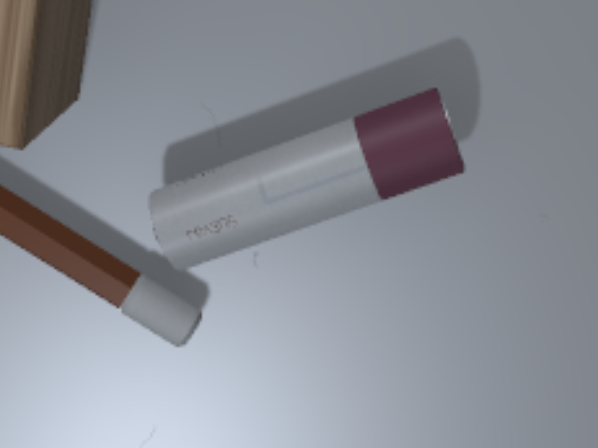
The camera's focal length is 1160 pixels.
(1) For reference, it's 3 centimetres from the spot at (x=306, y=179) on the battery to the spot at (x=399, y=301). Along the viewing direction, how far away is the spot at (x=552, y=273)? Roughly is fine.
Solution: 18 centimetres
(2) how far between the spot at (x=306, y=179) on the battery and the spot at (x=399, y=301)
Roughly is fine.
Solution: 3 centimetres
